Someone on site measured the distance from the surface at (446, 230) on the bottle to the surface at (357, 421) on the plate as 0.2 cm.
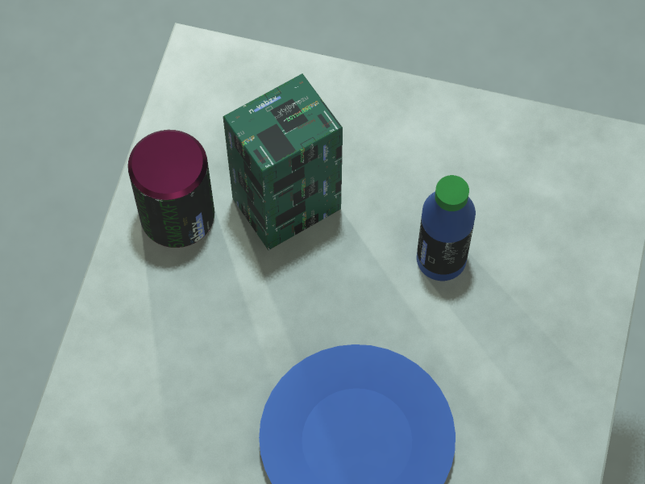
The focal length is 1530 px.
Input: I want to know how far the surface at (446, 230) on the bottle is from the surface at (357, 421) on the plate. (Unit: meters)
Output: Roughly 0.2 metres. The 0.2 cm figure must have the wrong number or unit.
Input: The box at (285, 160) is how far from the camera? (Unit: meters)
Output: 1.36 metres
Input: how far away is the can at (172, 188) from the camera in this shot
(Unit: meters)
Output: 1.4 metres
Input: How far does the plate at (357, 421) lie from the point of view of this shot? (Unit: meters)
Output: 1.41 metres
